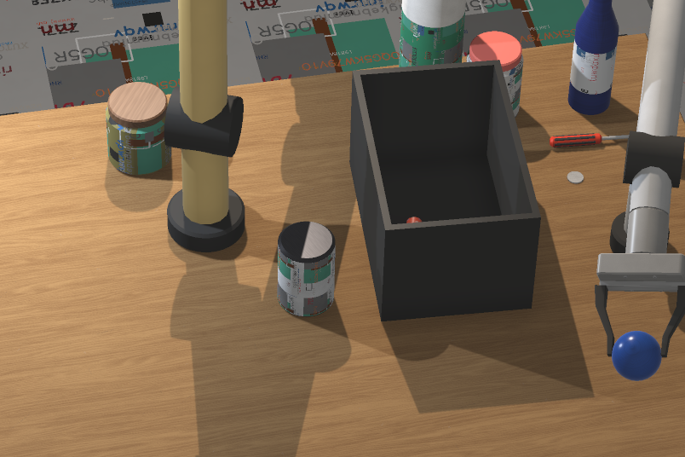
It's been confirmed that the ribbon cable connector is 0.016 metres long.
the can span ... 0.13 metres
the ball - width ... 0.05 metres
